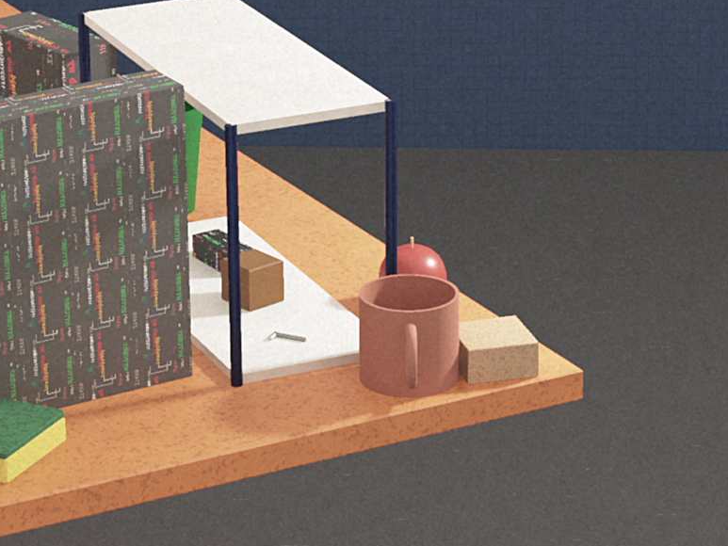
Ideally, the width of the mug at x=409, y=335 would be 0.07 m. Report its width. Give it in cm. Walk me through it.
Distance from the camera ≈ 267.8 cm
Edges: (359, 336), (458, 336)
Span in the image = 458 − 359 = 99 px
Focal length ≈ 3040 px
Real span = distance from the camera × span in the image / focal length = 267.8 × 99 / 3040 = 8.7 cm
